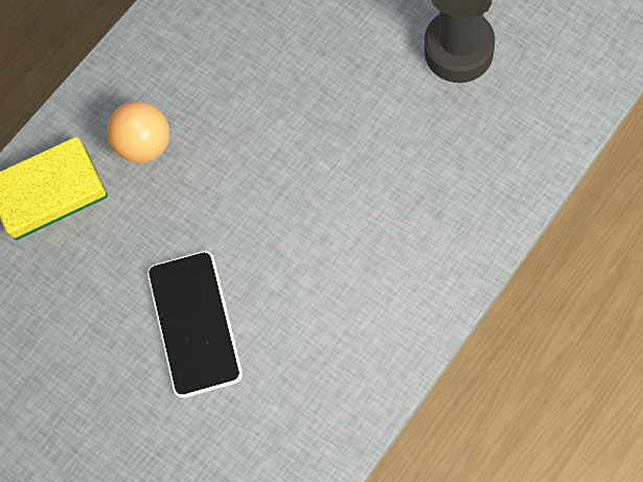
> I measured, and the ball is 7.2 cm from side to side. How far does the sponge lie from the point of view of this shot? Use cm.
roughly 121.9 cm
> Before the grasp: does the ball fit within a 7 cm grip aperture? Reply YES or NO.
NO
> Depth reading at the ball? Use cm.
roughly 119.4 cm
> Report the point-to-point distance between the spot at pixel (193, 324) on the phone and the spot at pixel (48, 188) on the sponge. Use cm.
roughly 24.8 cm
